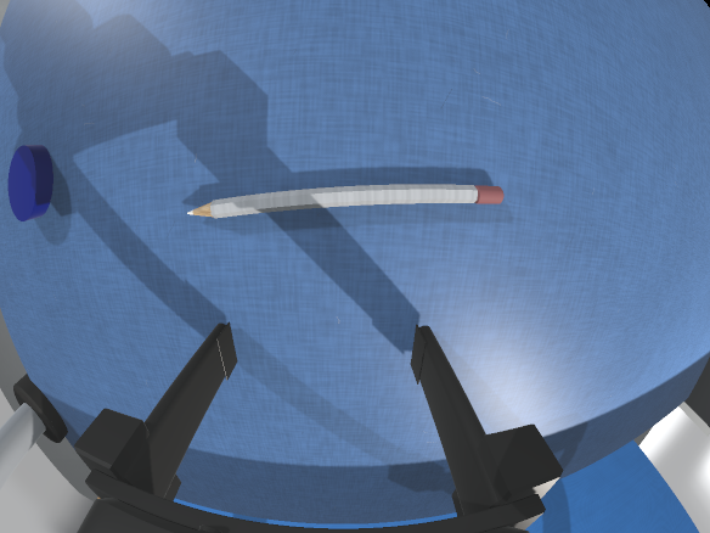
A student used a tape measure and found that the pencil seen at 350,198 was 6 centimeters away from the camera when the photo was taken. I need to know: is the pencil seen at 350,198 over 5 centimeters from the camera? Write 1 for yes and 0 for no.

1

